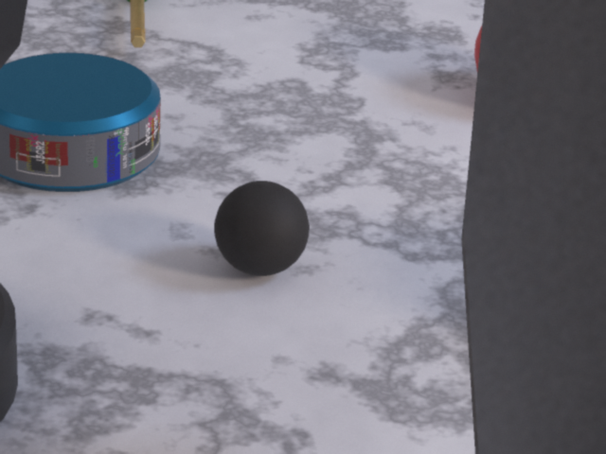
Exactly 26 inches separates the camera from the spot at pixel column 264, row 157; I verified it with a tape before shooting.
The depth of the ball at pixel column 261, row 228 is 22 inches.
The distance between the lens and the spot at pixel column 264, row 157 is 26 inches.
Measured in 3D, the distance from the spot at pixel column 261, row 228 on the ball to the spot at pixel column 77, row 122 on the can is 3 inches.
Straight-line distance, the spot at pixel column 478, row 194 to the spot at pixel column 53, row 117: 9 inches.
